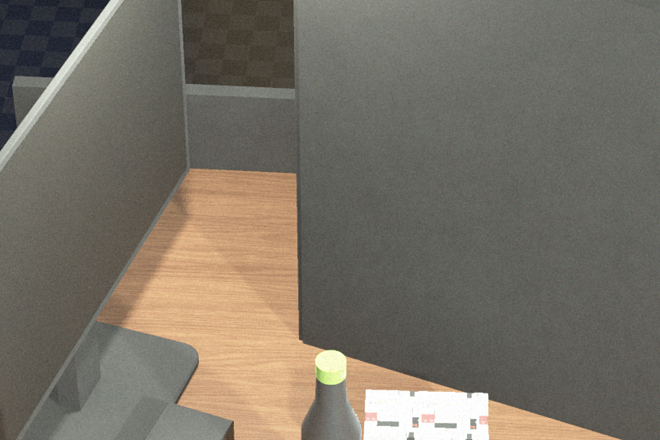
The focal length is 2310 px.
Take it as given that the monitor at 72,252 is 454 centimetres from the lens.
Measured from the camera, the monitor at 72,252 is 454 centimetres away.
